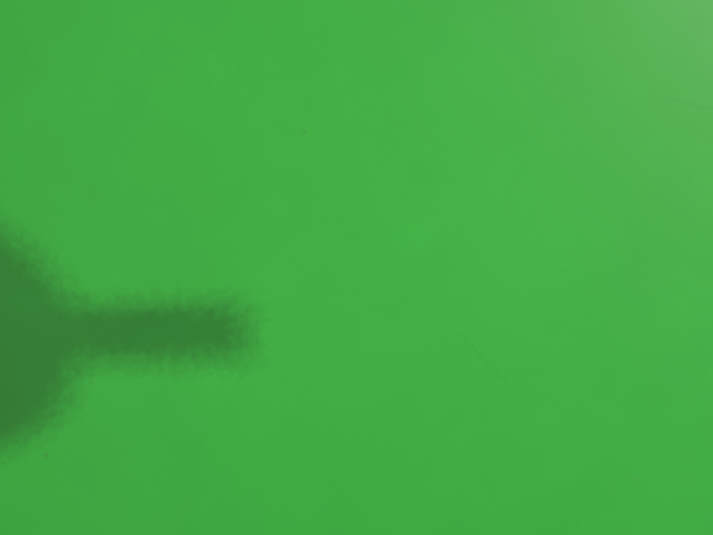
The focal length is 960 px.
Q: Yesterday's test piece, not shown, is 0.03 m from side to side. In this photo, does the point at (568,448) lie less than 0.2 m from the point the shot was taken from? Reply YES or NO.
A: NO
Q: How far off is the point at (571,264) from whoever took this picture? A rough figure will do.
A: 0.23 m
